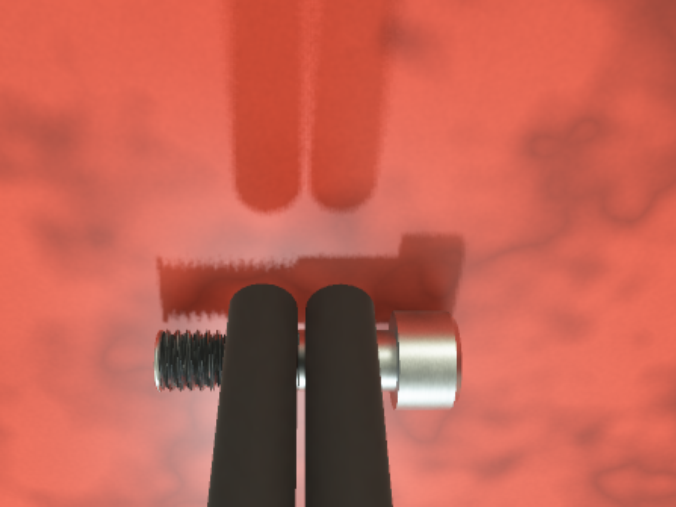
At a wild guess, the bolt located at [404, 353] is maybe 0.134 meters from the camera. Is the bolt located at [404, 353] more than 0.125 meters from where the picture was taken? No.
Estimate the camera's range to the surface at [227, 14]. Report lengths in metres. Roughly 0.089 meters.
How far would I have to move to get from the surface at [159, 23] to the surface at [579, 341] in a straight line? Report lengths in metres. Roughly 0.069 meters.
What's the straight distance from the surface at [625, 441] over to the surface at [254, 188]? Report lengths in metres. Roughly 0.07 meters.
